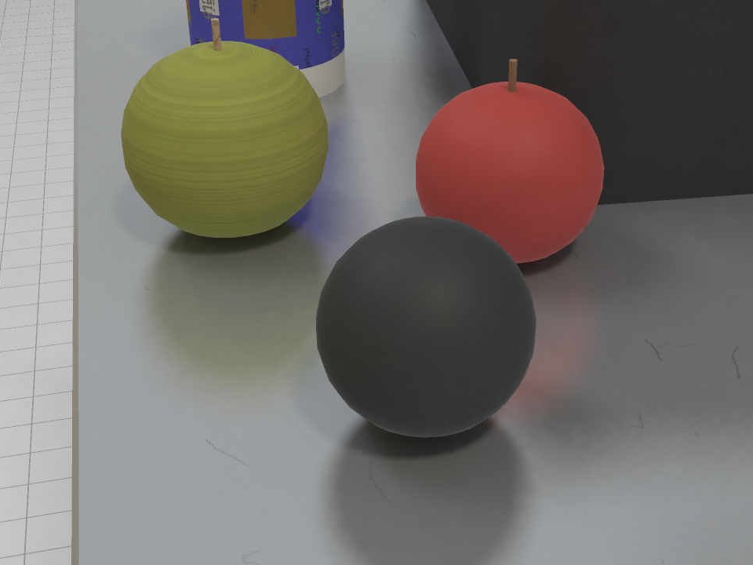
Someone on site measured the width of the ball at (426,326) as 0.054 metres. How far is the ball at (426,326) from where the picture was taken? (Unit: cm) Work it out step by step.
Real span = 5.4 cm (your figure)
Edge pixels: (316, 326), (535, 326)
Span in pixels = 535 - 316 = 219 px
Focal length: about 1170 px
Distance from the camera = focal length * real span / span in pixels = 1170 * 5.4 / 219 = 28.8 cm
